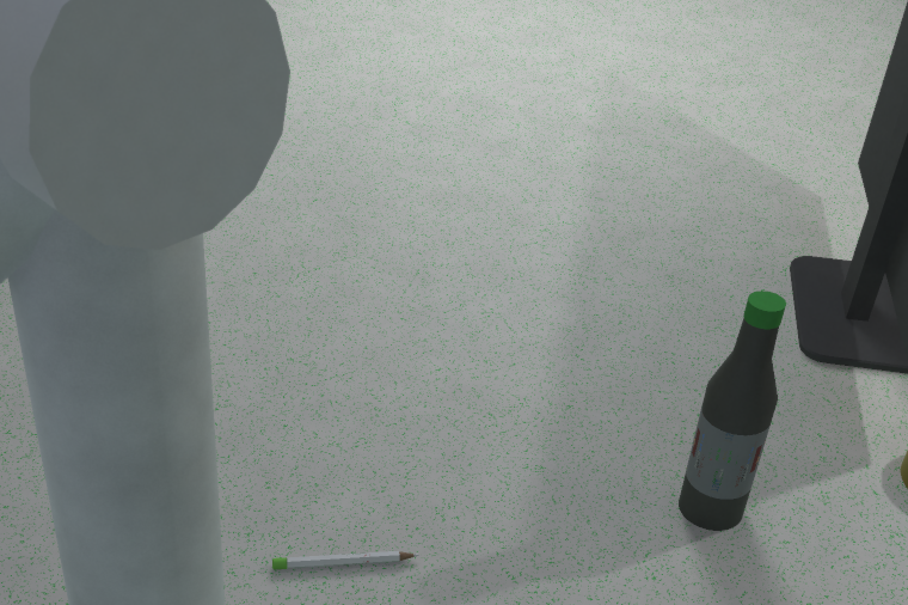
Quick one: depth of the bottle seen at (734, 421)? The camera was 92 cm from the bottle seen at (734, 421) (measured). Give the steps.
Distance ≈ 92.0 cm (your figure)
No estimate is needed, so the answer is 92.0 cm.
